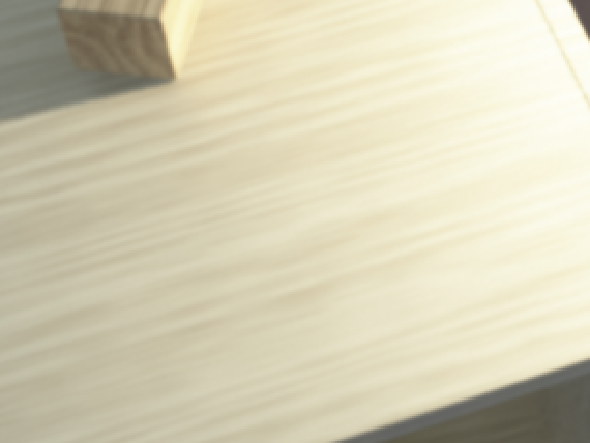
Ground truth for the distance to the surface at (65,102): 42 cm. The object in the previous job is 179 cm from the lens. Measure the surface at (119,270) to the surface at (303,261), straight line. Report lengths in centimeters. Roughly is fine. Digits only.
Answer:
4
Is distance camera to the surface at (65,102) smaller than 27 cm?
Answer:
Nope.
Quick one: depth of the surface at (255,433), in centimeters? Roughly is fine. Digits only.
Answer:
36
